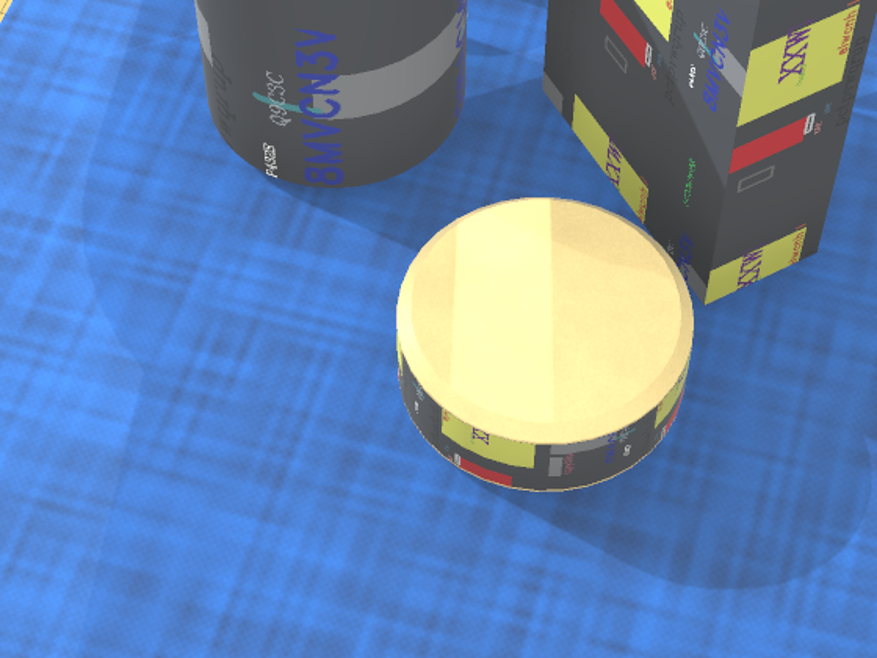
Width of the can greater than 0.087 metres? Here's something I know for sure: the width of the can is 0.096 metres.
yes
